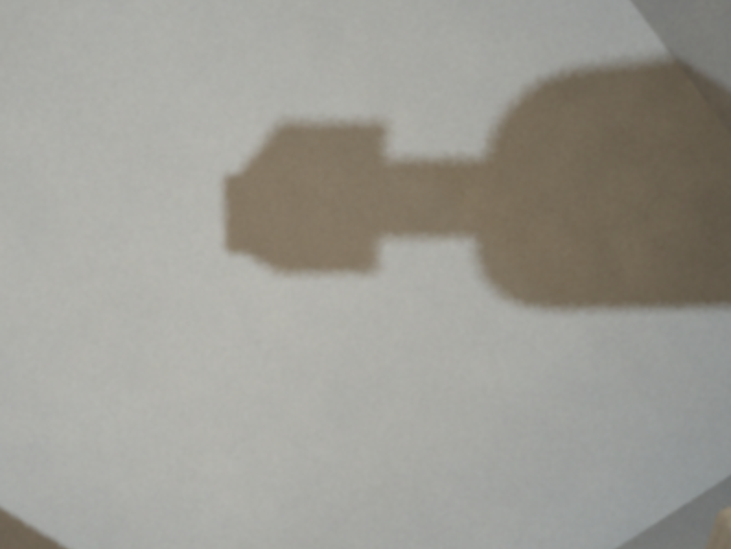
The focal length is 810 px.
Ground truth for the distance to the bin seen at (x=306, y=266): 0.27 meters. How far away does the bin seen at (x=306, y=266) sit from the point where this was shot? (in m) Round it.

That's 0.27 meters.

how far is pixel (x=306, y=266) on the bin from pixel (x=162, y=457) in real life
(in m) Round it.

I get 0.1 meters.

